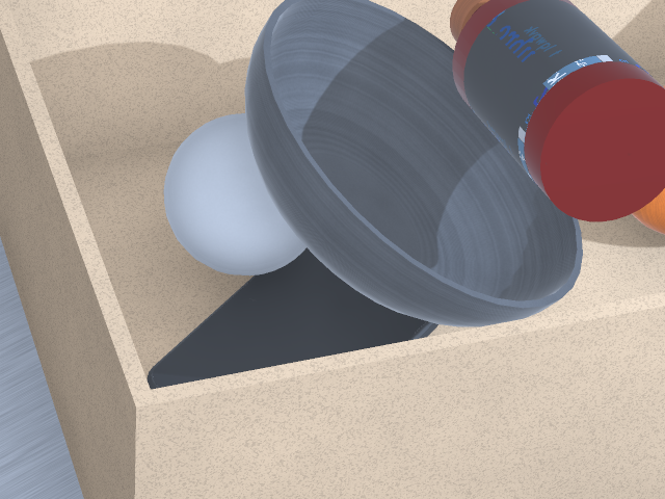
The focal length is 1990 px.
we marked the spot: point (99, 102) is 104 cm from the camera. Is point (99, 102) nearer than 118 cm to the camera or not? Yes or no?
Yes

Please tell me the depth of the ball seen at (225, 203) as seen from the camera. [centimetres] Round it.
The ball seen at (225, 203) has a depth from the camera of 94 cm.

